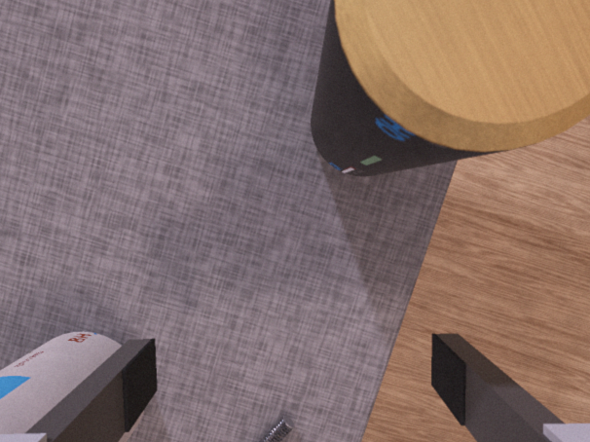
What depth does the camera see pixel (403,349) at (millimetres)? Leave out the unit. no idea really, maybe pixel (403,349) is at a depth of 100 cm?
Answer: 886
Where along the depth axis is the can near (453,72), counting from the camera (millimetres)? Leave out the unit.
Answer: 60
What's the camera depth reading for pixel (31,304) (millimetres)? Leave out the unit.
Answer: 202
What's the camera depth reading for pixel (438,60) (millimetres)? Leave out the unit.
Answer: 60
